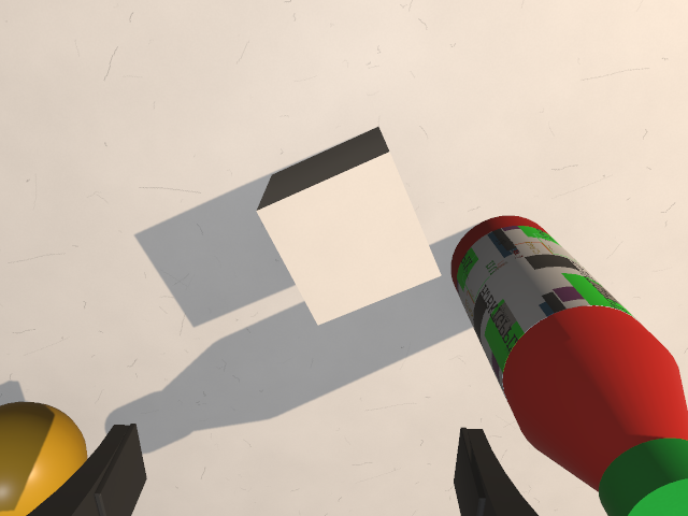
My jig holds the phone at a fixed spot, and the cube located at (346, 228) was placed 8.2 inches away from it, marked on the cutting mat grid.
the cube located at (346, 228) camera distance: 8.2 inches.
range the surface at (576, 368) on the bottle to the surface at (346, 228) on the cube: 3.7 inches.
